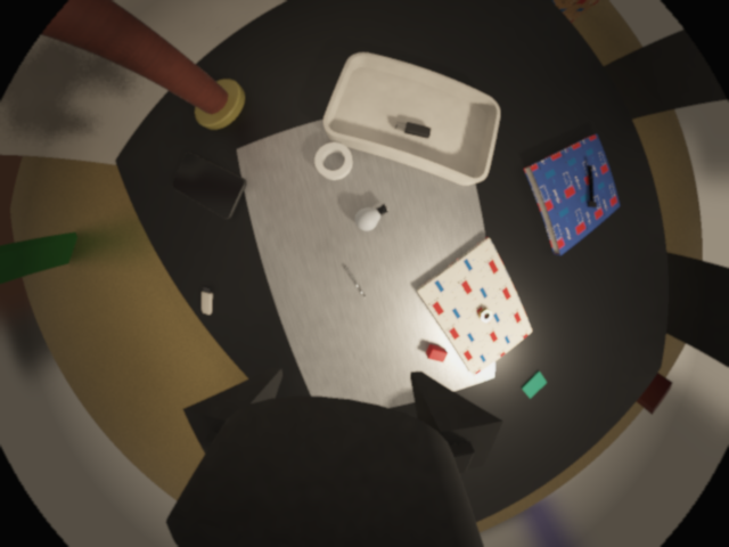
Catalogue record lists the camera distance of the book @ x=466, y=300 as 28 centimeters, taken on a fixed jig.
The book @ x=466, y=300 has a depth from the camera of 28 centimeters.
